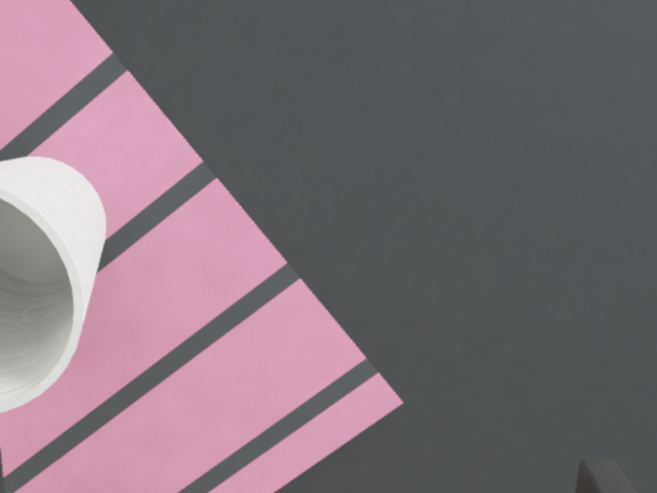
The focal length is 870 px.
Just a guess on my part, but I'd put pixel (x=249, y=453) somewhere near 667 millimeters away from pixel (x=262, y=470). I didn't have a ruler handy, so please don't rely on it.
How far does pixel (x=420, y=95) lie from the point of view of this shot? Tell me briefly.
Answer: The depth is 360 millimeters.
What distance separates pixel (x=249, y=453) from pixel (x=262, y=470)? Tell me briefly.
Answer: Roughly 11 millimeters.
